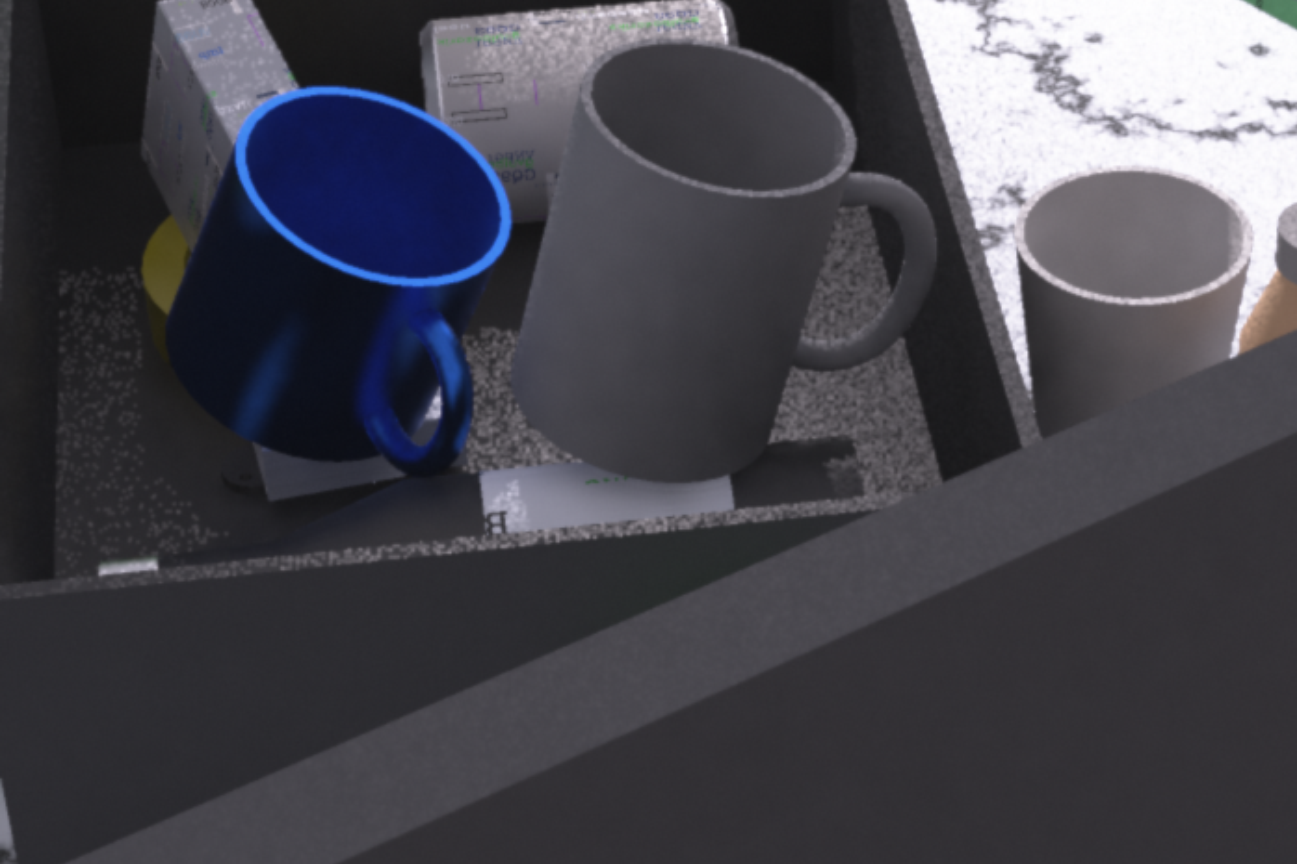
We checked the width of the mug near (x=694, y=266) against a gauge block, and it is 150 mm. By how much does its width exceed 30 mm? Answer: It works out to 120 mm.
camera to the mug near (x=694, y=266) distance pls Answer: 1378 mm from the camera.
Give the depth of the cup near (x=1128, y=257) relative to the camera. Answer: That's 1552 mm.
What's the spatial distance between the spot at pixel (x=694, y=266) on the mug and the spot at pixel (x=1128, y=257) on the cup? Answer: Straight line: 241 mm.
